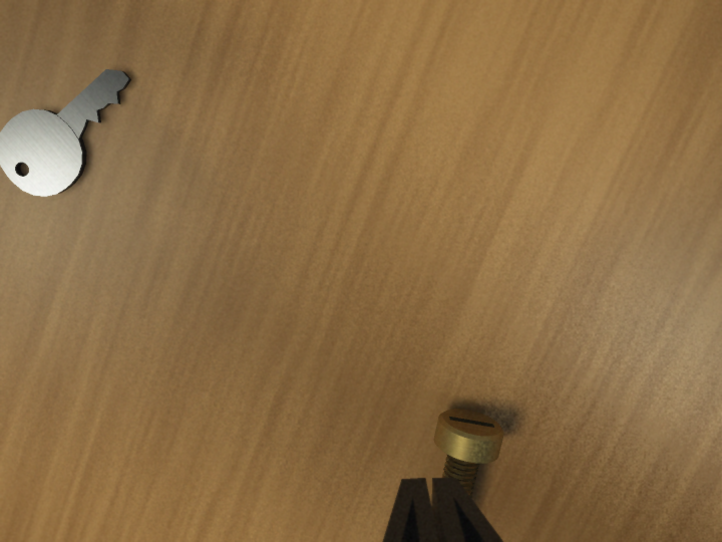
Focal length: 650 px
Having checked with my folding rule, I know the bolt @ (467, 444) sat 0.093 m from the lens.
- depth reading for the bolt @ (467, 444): 0.093 m
